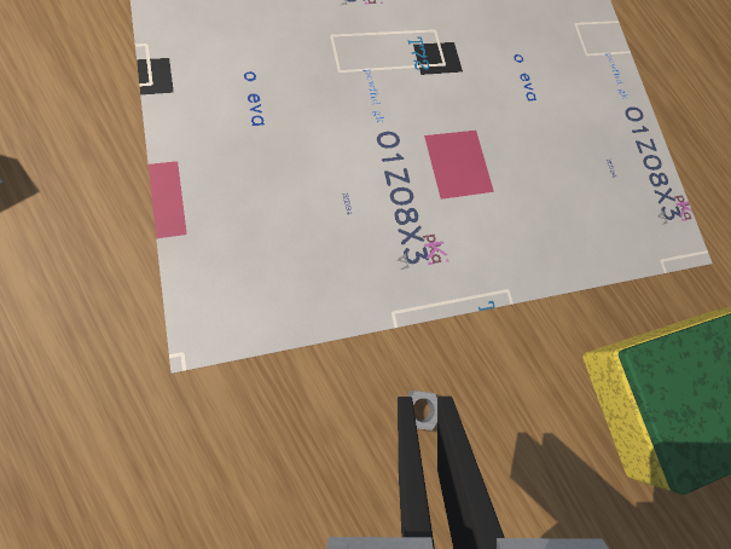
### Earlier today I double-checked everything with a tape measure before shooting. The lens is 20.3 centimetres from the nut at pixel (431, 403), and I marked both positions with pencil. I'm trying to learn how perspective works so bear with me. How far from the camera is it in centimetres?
20.3

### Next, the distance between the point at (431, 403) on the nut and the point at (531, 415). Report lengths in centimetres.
5.6

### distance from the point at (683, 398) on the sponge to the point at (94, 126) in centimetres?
31.5

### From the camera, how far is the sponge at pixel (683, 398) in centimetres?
19.6

